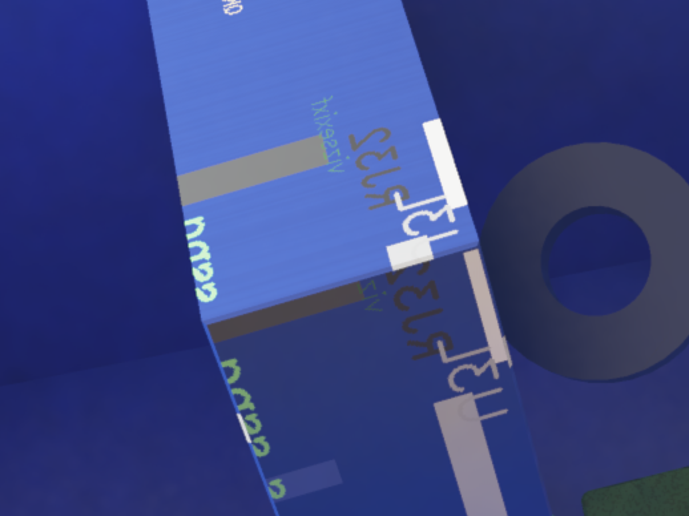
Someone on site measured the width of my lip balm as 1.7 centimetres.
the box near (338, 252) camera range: 55 centimetres.
